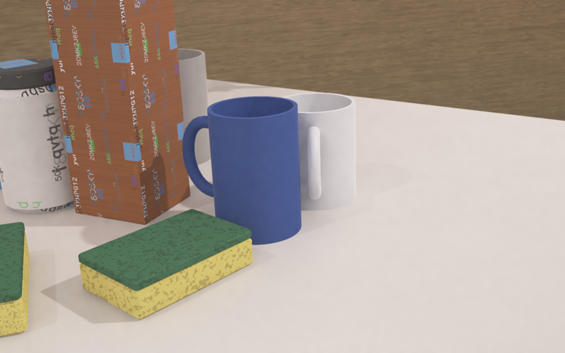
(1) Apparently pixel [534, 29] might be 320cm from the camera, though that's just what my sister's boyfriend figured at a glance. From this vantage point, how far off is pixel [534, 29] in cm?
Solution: It's 349.6 cm away.
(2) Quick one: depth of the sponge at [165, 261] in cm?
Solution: That's 44.6 cm.
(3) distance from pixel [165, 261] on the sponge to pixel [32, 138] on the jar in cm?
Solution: My estimate is 20.1 cm.
